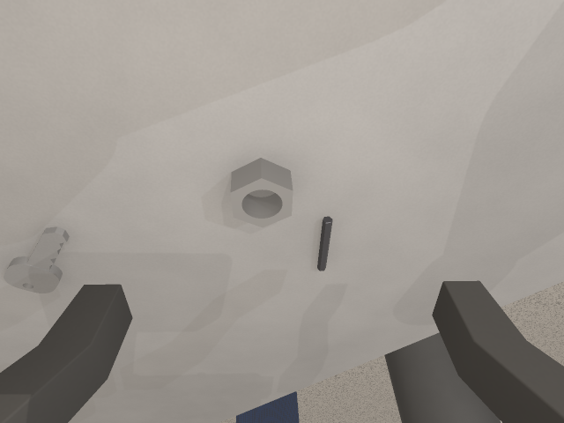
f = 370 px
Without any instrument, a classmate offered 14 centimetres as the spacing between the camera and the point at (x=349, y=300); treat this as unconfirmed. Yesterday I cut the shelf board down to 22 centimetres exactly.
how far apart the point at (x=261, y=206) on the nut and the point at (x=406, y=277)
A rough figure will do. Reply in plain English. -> Straight-line distance, the point at (x=261, y=206) on the nut to the point at (x=406, y=277): 9 centimetres.
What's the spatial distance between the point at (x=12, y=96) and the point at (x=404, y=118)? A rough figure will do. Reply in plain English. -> In the real scene, the point at (x=12, y=96) and the point at (x=404, y=118) are separated by 11 centimetres, point to point.
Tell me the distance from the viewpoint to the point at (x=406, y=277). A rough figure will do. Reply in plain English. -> Relative to the camera, the point at (x=406, y=277) sits at a depth of 17 centimetres.
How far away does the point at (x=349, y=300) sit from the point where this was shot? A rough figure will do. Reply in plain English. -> The camera is separated from the point at (x=349, y=300) by 18 centimetres.
